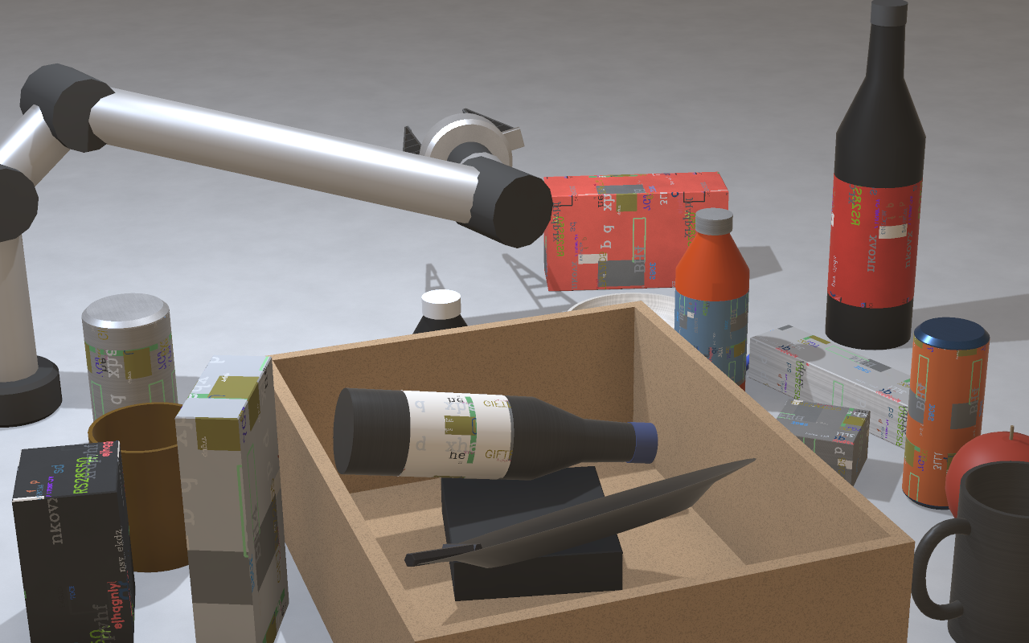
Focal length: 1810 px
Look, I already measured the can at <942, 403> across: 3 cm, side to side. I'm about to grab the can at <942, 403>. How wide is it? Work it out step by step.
Actual size = 3.0 cm (from the question)
Answer: 3.0 cm
